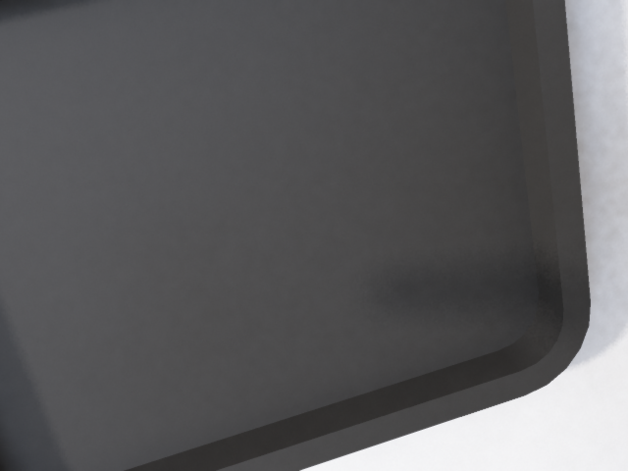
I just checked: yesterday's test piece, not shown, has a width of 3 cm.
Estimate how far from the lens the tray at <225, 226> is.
Around 15.2 cm.
